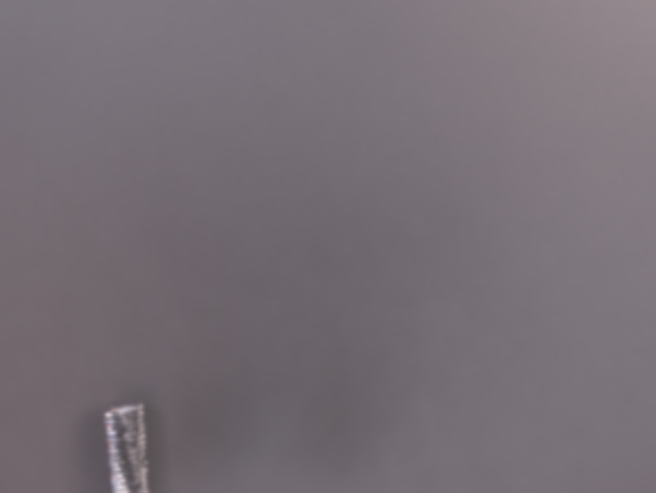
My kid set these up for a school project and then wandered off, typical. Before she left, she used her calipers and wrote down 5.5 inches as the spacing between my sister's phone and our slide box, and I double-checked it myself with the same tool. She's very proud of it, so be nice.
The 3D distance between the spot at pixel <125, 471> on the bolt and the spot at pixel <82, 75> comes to 2.4 inches.
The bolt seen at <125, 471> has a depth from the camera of 5.7 inches.
